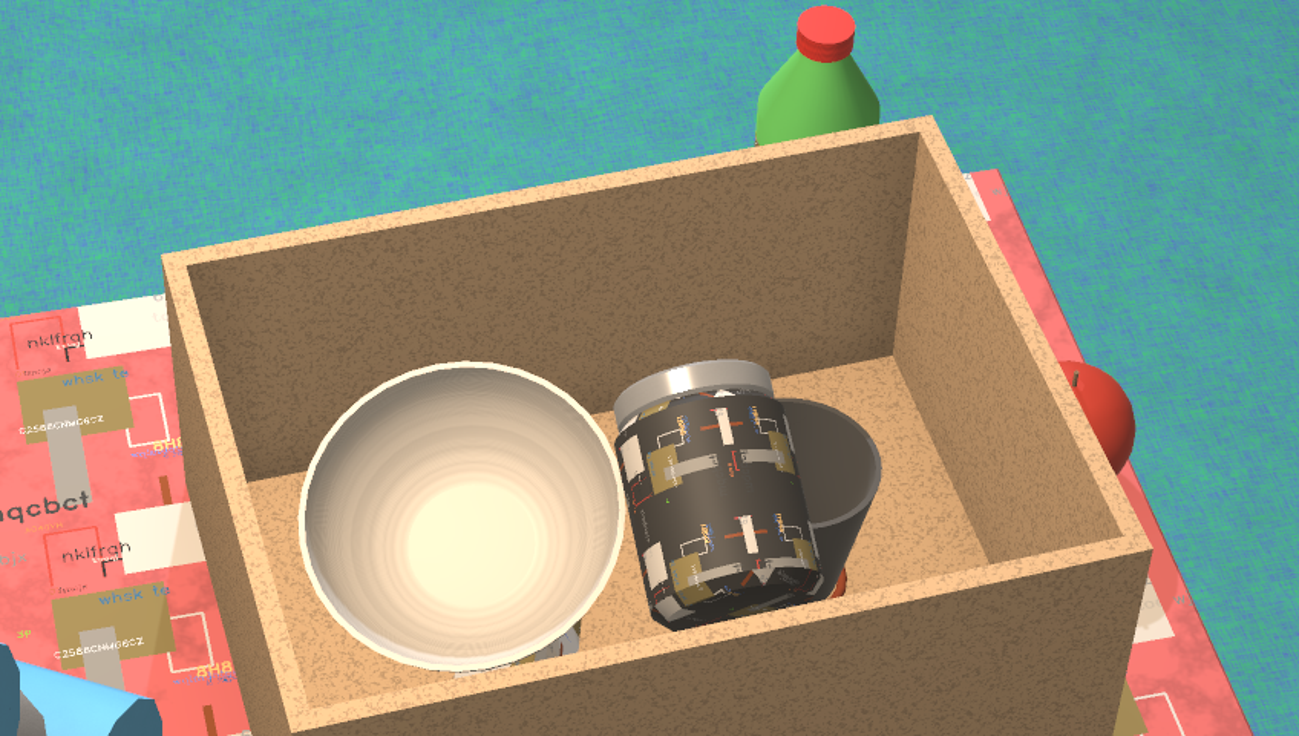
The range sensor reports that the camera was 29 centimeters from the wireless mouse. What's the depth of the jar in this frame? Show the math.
Actual span ≈ 11.9 cm
Endpoints: (687, 365), (741, 617)
Apparent span = √((741 - 687)² + (617 - 365)²) = 258 px
Focal length ≈ 3360 px
Distance = focal length · actual span / apparent span = 3360 · 11.9 / 258 = 155.0 cm
